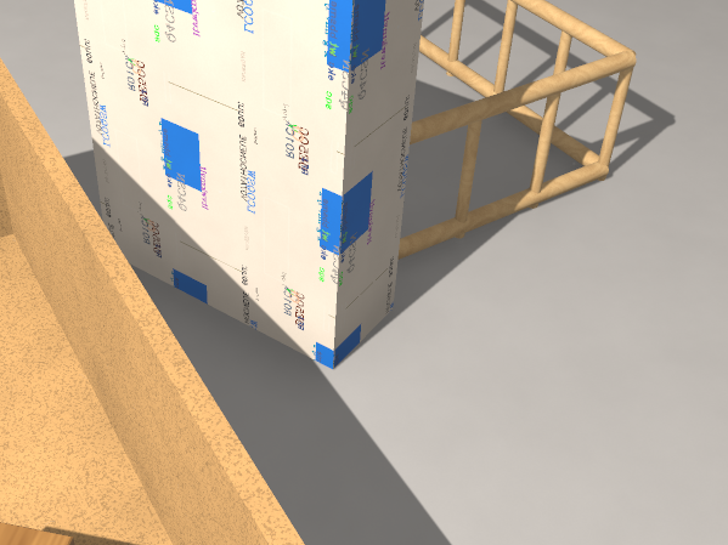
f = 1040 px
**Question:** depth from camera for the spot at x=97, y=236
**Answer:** 0.416 metres

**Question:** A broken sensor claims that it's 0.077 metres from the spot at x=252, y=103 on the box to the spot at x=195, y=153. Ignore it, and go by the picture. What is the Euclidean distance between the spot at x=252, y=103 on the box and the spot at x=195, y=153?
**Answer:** 0.055 metres

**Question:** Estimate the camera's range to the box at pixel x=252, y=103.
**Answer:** 0.463 metres

